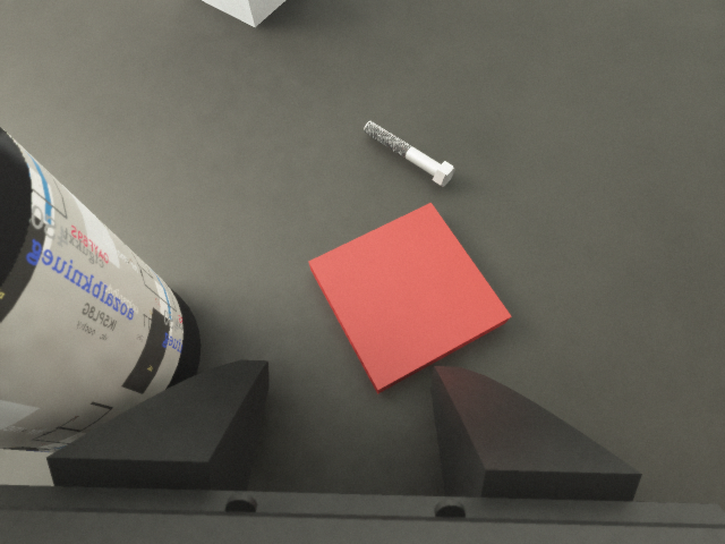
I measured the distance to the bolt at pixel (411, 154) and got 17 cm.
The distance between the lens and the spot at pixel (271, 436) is 13.6 cm.
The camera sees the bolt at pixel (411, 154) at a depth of 17 cm.
